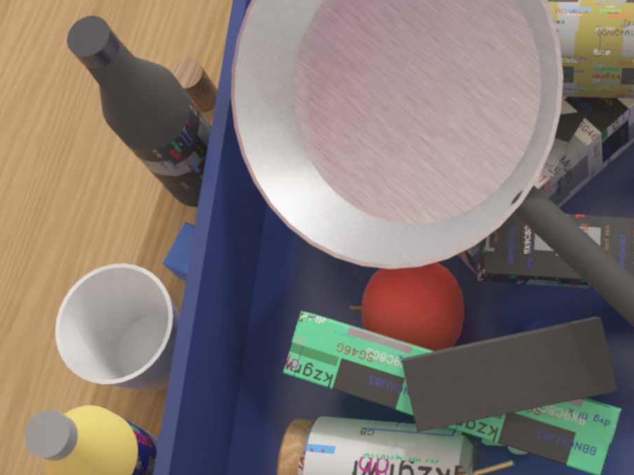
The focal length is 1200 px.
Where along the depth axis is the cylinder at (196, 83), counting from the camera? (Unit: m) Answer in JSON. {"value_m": 0.974}
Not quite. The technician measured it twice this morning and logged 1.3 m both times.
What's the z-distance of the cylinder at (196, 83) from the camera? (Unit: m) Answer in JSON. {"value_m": 1.3}
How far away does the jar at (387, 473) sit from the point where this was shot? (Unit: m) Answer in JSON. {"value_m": 1.057}
